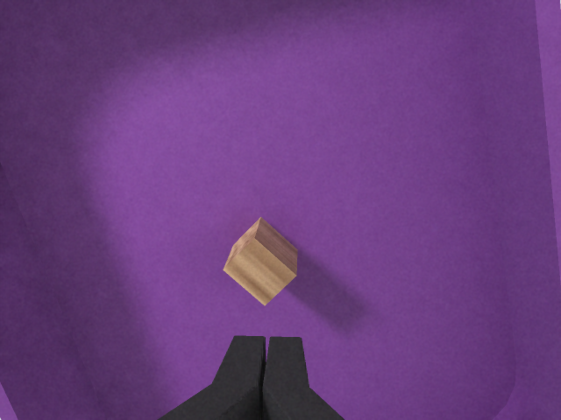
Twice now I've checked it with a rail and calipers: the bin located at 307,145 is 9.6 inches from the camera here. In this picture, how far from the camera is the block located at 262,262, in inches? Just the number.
8.9
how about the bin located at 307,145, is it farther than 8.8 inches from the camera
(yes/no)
yes
